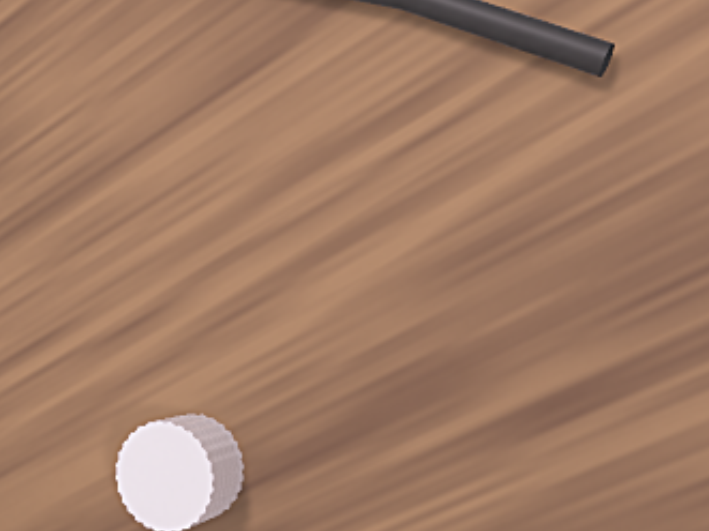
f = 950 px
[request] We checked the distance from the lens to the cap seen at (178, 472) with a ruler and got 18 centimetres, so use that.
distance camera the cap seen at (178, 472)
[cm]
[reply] 18
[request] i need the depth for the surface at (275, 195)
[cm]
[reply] 18.9
